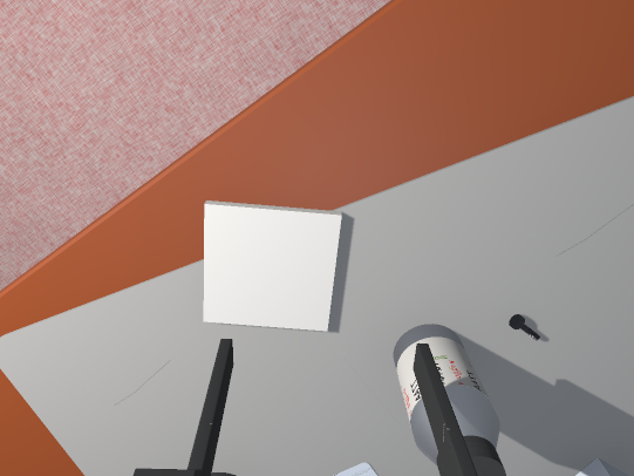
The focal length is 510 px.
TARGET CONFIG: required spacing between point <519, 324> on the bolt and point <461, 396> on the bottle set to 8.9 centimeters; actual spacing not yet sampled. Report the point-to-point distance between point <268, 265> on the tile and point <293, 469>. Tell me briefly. It's about 17.3 centimeters.
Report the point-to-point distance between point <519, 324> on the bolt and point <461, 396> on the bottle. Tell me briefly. Around 8 centimeters.
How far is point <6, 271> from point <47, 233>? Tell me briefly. Somewhere around 14.2 centimeters.
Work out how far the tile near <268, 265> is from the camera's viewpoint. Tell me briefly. About 30.3 centimeters.
